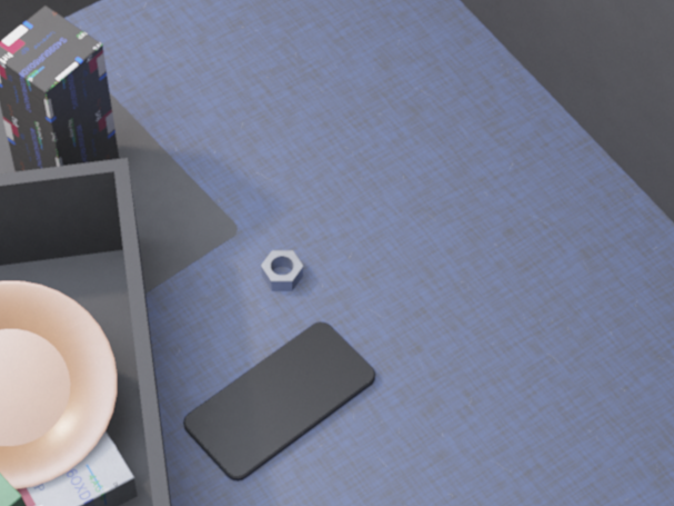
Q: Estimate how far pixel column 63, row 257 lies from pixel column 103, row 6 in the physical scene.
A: around 1 foot
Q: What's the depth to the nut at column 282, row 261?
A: around 5.5 feet
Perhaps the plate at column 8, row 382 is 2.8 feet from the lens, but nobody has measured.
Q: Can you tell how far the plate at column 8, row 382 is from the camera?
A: around 5 feet
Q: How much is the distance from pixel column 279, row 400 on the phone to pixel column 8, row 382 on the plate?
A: around 0.7 feet
